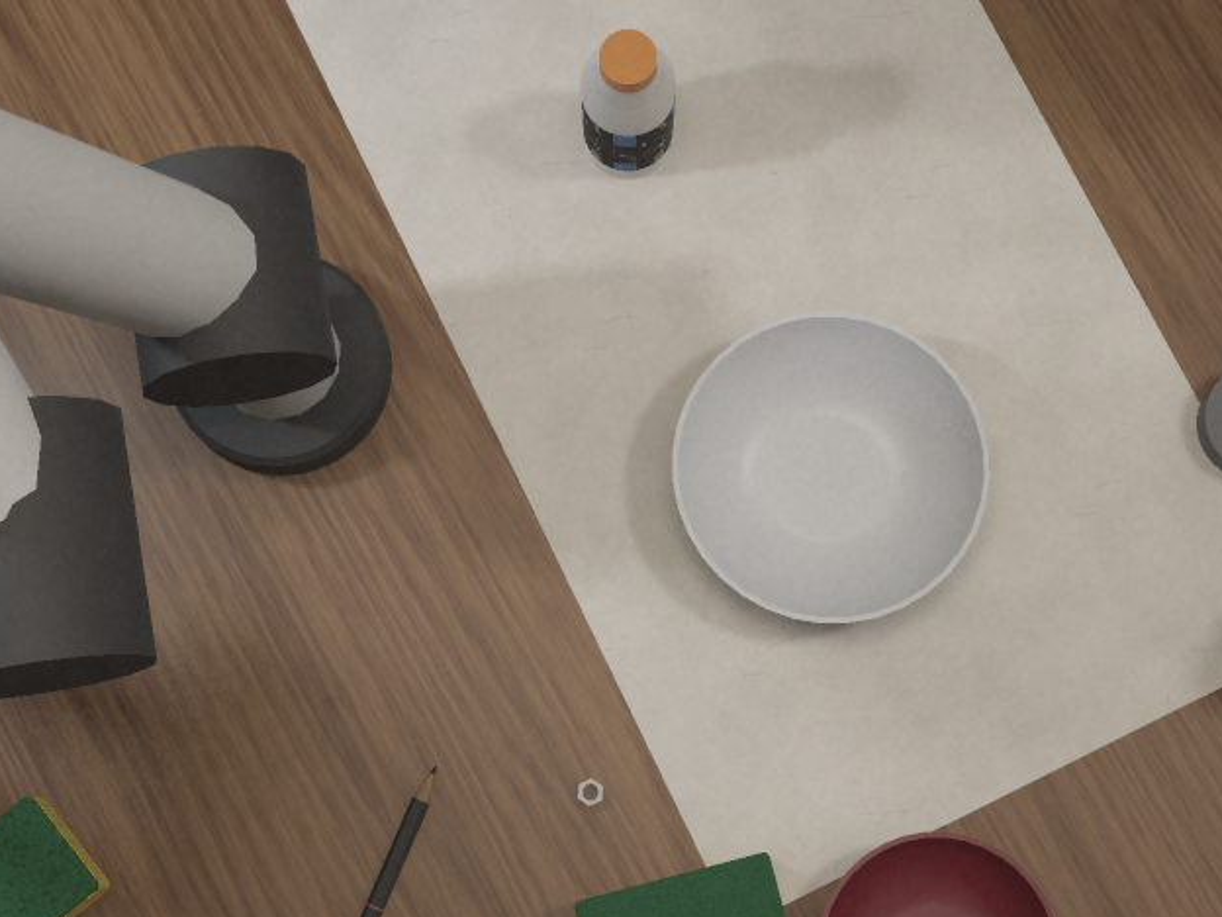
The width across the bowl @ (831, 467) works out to 16.8 centimetres.
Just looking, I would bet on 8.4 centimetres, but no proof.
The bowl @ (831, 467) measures 16.8 centimetres across.
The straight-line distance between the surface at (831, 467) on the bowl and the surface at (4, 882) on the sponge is 49.1 centimetres.
